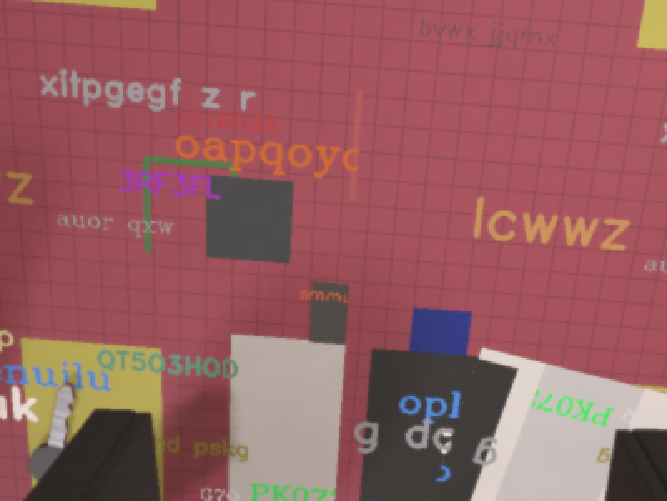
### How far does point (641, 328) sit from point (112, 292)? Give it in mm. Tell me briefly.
About 200 millimeters apart.

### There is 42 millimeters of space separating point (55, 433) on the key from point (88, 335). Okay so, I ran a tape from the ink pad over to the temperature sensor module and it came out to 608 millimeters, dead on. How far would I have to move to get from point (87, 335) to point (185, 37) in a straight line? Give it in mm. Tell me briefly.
Straight line: 113 millimeters.

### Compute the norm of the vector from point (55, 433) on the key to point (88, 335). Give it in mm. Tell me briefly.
Straight line: 42 millimeters.

